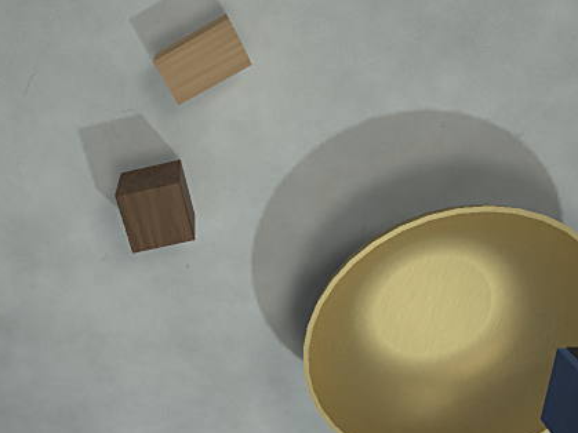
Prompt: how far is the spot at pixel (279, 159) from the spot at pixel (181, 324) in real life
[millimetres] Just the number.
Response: 126

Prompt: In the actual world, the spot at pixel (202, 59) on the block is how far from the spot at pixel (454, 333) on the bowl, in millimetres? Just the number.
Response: 242

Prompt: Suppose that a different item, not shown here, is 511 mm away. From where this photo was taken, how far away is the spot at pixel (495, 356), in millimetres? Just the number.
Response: 449

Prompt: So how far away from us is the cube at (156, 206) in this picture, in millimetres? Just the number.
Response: 346

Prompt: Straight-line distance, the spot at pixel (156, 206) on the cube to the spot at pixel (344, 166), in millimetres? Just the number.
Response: 113

